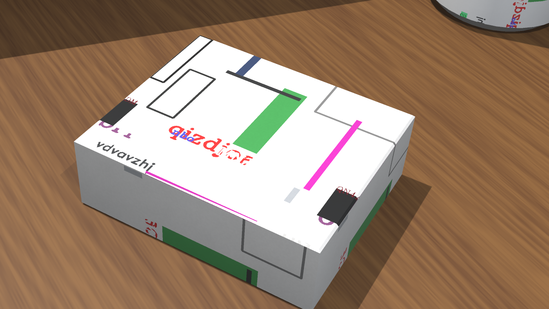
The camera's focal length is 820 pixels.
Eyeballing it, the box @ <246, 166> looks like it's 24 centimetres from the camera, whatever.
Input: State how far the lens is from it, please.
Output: 26.9 centimetres
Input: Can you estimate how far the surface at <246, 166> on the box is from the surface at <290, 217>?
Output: 2.7 centimetres
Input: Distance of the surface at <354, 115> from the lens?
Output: 29.4 centimetres
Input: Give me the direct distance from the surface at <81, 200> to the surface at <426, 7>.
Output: 20.8 centimetres
